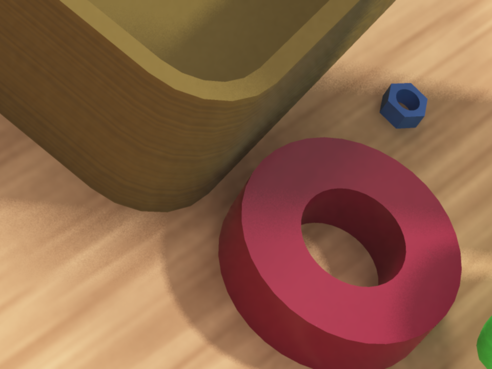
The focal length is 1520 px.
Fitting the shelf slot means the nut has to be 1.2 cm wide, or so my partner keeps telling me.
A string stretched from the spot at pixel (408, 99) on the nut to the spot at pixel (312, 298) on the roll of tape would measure 10.1 cm.
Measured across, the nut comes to 1.4 cm.
